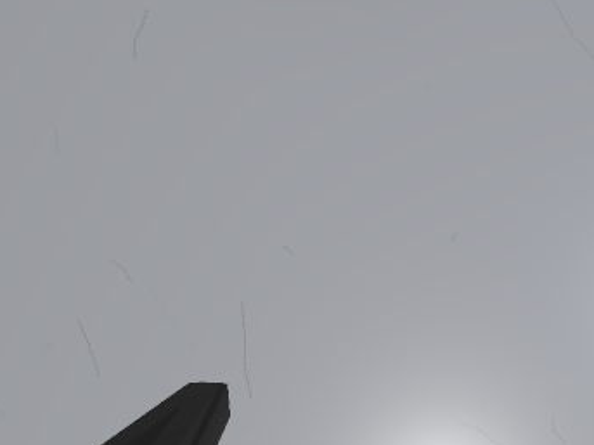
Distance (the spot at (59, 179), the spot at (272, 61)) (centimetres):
7.1
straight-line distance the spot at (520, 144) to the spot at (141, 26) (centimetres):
10.5
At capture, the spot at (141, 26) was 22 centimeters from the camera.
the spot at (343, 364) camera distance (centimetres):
23.8
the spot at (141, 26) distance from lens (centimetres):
22
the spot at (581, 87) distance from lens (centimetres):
20.1
